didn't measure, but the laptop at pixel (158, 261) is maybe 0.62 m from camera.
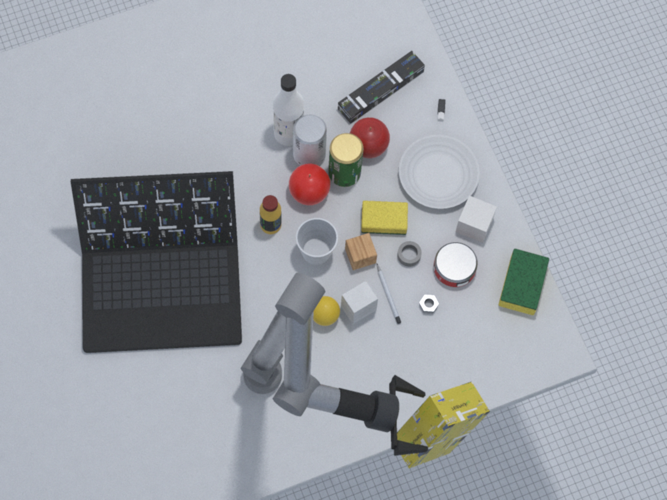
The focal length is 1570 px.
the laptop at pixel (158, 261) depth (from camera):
3.1 m
